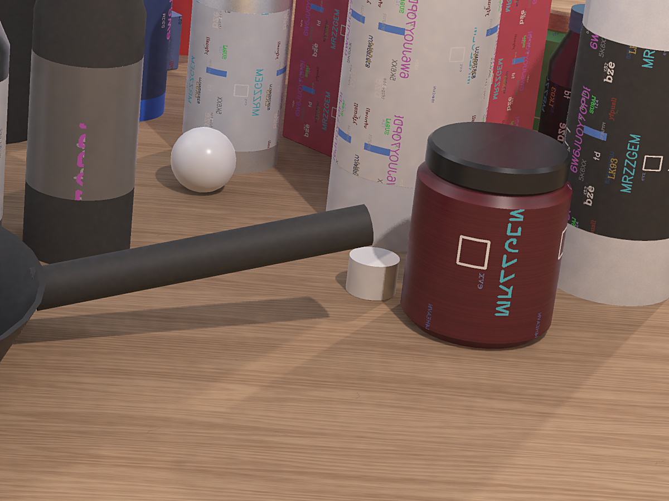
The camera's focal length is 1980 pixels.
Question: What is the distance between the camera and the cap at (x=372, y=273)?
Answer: About 107.9 cm.

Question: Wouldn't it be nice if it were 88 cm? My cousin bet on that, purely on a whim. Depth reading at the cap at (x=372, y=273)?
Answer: Close to 107.9 cm.

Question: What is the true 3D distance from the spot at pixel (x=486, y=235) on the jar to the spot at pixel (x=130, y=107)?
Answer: That's roughly 20.6 cm.

